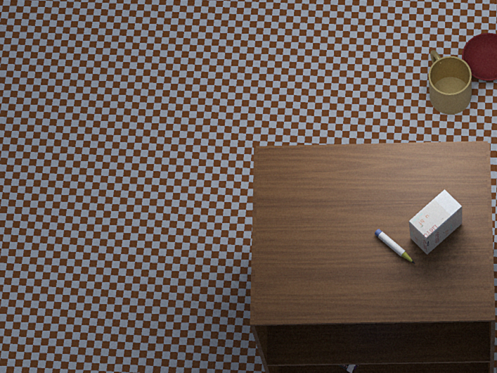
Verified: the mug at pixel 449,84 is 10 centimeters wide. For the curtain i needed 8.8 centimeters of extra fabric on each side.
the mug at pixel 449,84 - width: 10 centimeters
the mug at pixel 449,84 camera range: 474 centimeters
